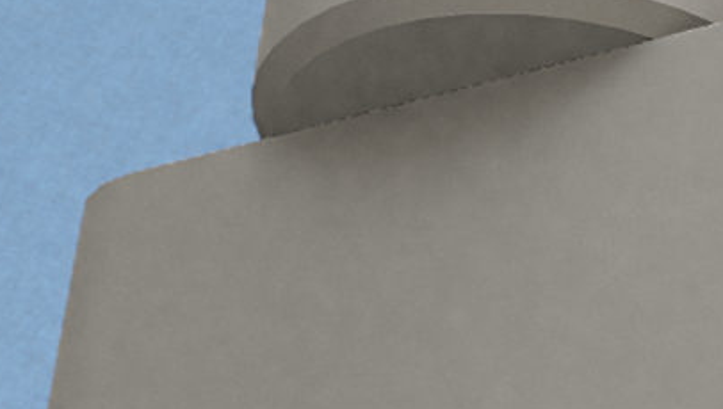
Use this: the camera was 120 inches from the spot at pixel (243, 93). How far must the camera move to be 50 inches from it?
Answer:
70 inches
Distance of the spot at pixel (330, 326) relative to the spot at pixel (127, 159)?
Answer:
99.1 inches
